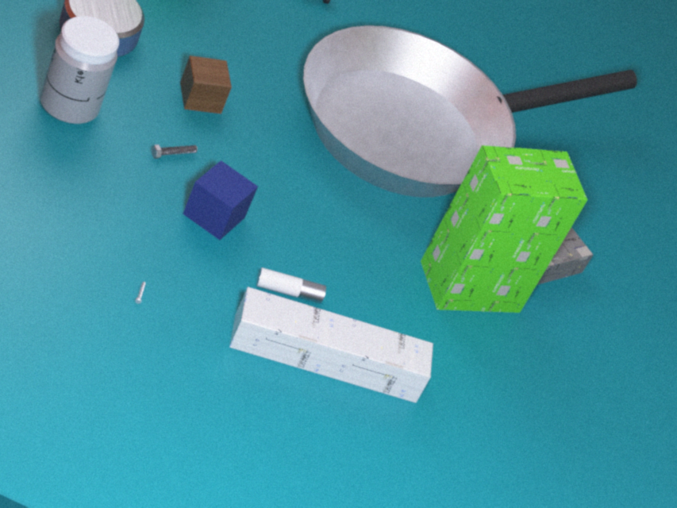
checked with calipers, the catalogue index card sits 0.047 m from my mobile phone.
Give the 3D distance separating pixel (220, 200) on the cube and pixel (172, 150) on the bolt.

roughly 0.11 m

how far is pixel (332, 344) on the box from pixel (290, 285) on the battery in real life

roughly 0.1 m

